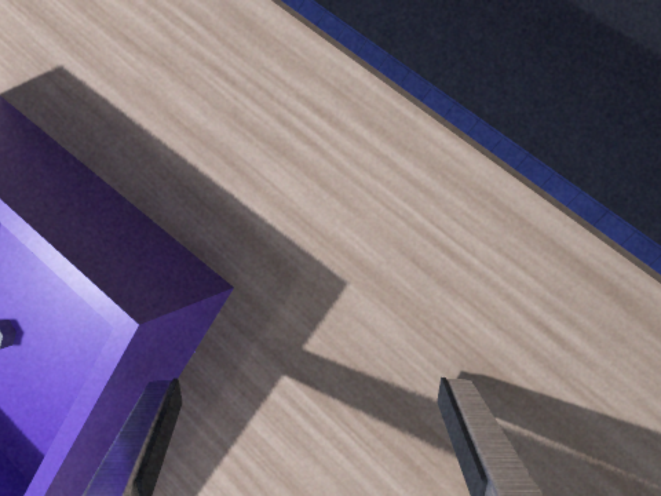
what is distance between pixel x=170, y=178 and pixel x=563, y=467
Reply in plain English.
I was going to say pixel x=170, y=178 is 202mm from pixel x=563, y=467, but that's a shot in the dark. Straight-line distance, pixel x=170, y=178 to pixel x=563, y=467: 164mm.
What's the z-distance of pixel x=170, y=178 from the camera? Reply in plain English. Pixel x=170, y=178 is at a depth of 167mm.
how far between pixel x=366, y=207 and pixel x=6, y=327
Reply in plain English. The Euclidean distance from pixel x=366, y=207 to pixel x=6, y=327 measures 177mm.
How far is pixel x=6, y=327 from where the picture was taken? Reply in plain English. Seen from the camera, pixel x=6, y=327 lies at a depth of 193mm.
